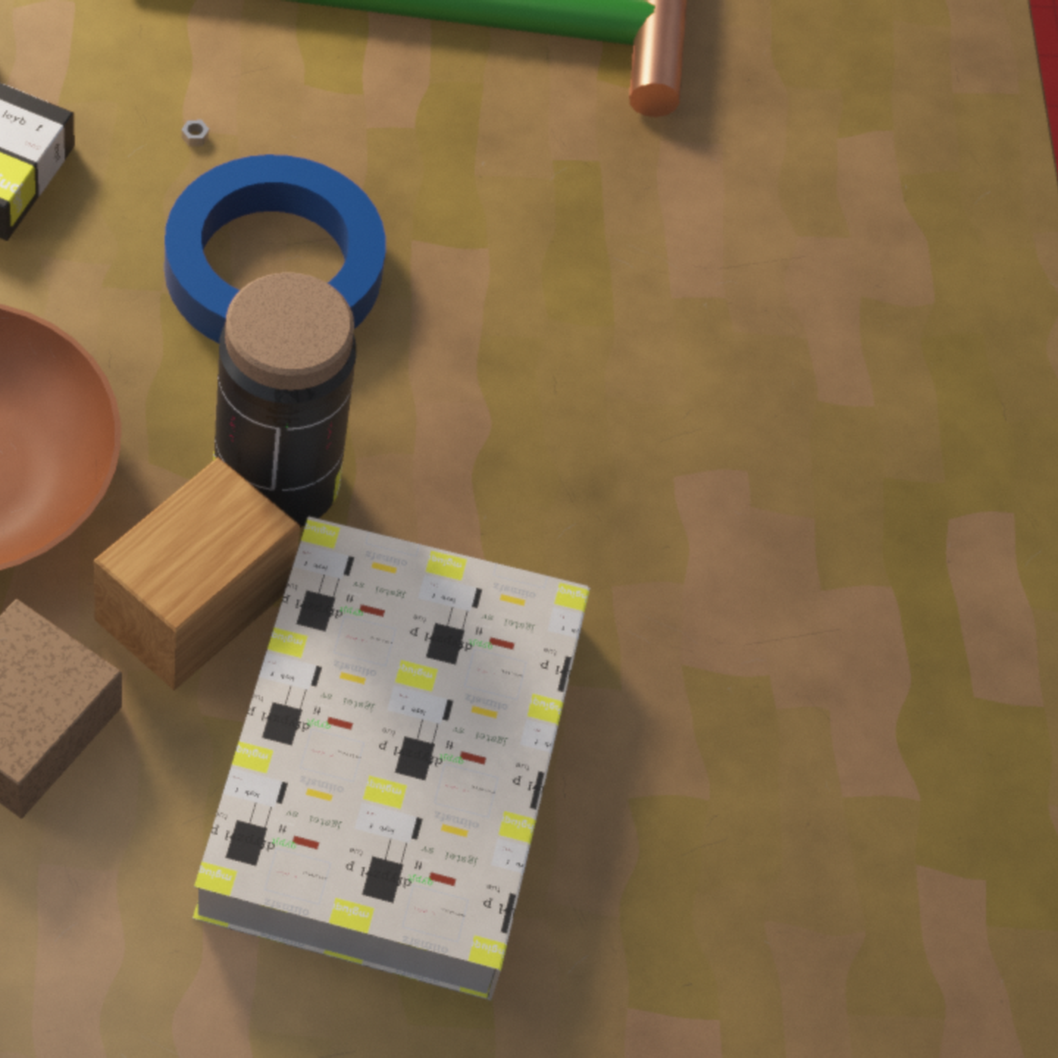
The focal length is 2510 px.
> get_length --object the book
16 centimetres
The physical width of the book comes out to 10.8 centimetres.
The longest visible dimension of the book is 16 centimetres.
